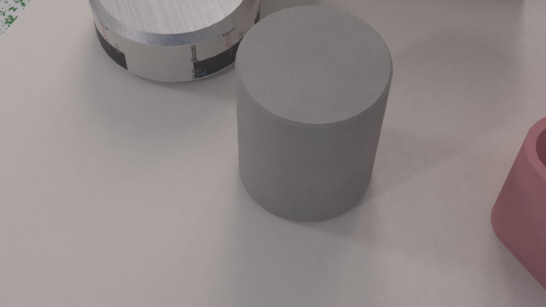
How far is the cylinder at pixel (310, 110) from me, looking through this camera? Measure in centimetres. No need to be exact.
32 cm
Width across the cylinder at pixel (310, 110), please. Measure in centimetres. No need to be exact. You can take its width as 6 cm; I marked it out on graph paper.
6 cm
